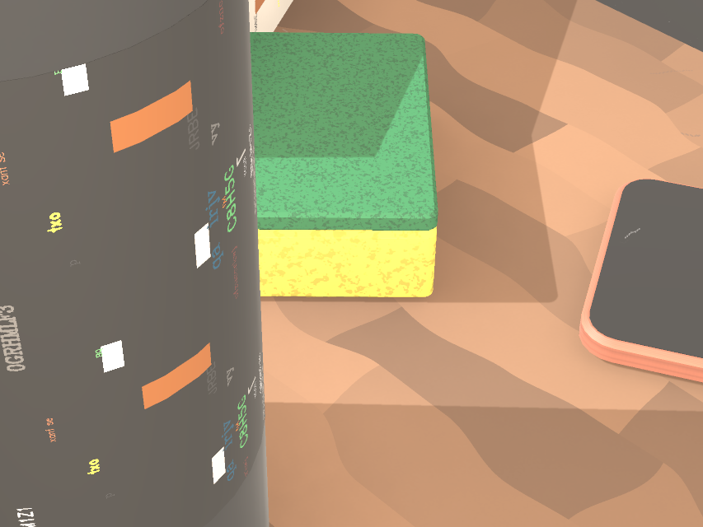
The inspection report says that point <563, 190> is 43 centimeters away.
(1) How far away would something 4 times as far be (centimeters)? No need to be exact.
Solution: That comes to 172 centimeters.
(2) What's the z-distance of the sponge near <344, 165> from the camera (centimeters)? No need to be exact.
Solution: The depth is 39 centimeters.
